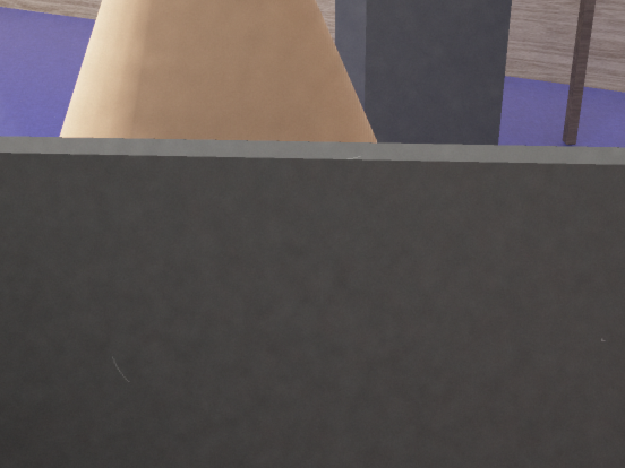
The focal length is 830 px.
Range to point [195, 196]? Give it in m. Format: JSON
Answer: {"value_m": 0.102}
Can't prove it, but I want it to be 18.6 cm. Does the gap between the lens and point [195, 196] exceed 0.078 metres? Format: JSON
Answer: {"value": true}
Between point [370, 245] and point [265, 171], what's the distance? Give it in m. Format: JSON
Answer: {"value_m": 0.016}
